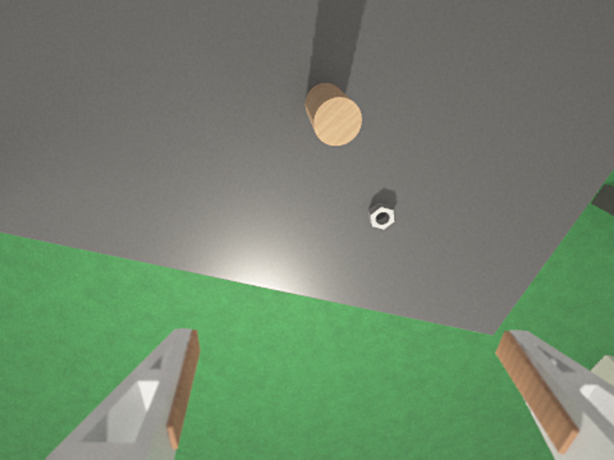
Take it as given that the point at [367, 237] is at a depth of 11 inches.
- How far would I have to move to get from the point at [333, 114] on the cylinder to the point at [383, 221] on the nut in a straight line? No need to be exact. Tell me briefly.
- I get 4 inches.
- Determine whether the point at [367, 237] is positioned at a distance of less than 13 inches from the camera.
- Yep.
